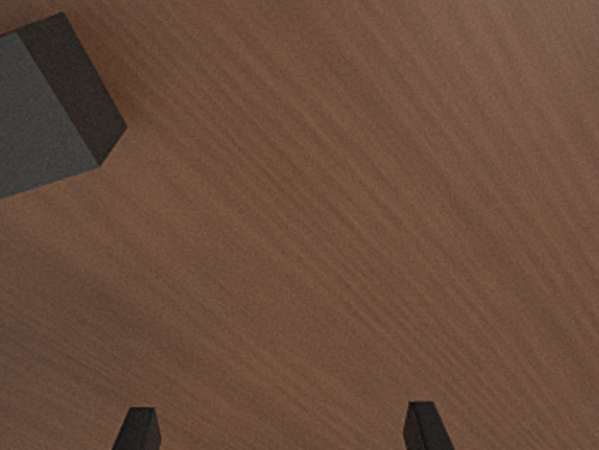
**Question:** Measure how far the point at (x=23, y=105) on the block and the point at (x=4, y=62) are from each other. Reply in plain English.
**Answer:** The direct distance between the point at (x=23, y=105) on the block and the point at (x=4, y=62) works out to 0.5 in.

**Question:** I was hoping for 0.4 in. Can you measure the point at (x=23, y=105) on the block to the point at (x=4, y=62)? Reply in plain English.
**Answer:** Measured point to point, the point at (x=23, y=105) on the block and the point at (x=4, y=62) are 0.5 in apart.

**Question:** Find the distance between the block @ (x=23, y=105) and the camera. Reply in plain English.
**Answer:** The z-distance from the camera to the block @ (x=23, y=105) is 4.7 in.

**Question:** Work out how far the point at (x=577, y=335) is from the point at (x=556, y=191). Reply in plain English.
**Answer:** The Euclidean distance from the point at (x=577, y=335) to the point at (x=556, y=191) measures 3.7 in.

